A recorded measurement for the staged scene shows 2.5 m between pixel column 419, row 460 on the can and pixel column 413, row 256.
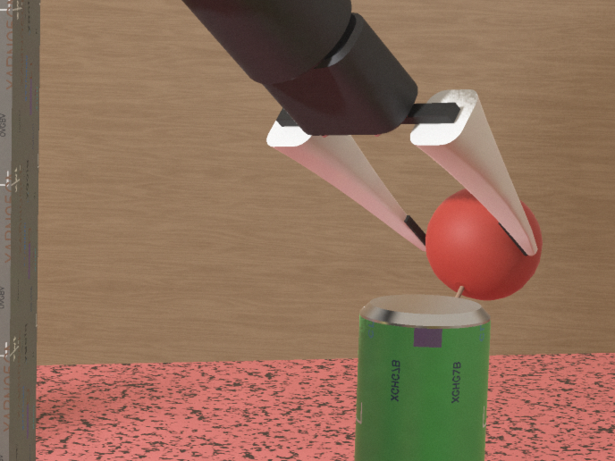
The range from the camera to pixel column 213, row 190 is 3.371 m.
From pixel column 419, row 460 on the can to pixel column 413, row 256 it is 2.5 m.
